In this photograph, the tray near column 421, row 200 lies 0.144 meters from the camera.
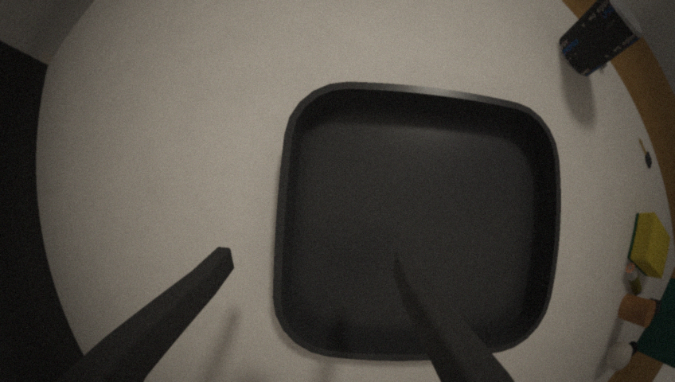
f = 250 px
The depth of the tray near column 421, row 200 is 0.144 meters.
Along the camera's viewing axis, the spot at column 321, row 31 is 0.164 meters out.
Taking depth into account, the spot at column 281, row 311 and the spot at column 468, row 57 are 0.217 meters apart.
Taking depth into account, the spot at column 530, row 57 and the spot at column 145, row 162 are 0.352 meters apart.
